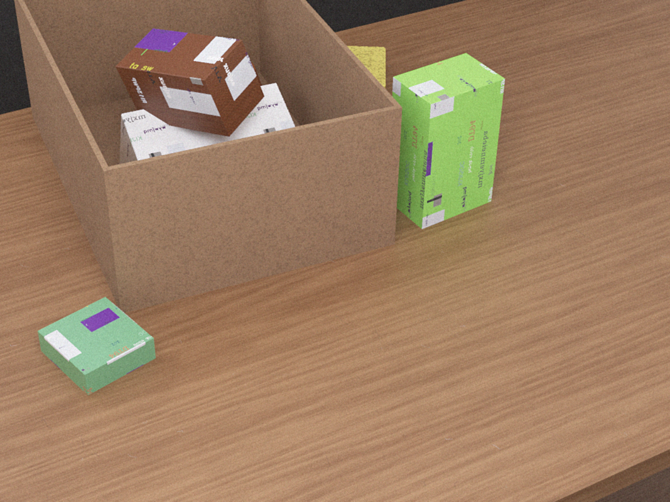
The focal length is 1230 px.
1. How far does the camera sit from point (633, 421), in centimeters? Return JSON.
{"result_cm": 111.1}
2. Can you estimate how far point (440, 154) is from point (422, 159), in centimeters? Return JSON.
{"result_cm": 1.9}
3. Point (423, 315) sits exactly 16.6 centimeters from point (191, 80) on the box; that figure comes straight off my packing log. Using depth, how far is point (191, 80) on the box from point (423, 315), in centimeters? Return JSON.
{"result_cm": 16.6}
